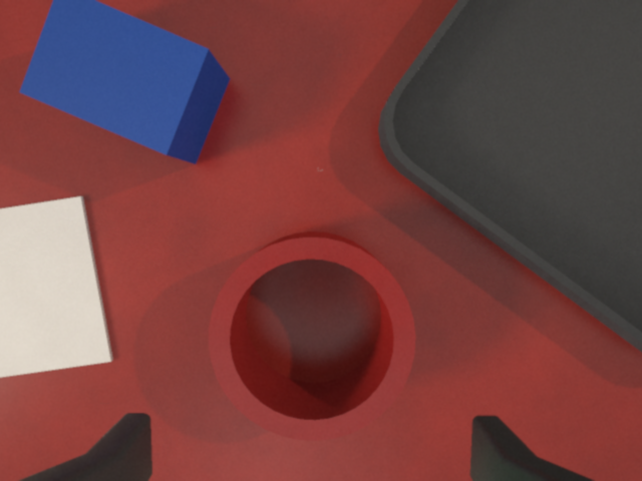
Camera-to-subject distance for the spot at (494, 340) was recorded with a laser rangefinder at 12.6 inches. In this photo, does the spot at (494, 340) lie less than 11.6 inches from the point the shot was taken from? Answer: No
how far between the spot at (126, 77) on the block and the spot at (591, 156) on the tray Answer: 11 inches
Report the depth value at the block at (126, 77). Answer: 9.8 inches
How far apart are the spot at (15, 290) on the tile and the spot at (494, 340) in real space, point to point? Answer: 12.5 inches
